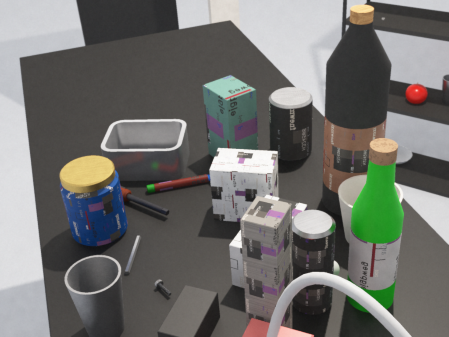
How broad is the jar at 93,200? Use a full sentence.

Measured across, the jar at 93,200 comes to 8.2 centimeters.

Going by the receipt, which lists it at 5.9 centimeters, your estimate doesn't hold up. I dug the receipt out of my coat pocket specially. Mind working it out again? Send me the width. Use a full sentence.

The jar at 93,200 measures 5.9 centimeters across.

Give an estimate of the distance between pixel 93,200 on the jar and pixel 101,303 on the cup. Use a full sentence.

The distance from pixel 93,200 on the jar to pixel 101,303 on the cup is 13.7 centimeters.

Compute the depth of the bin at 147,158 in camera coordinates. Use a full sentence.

The camera is separated from the bin at 147,158 by 74.4 centimeters.

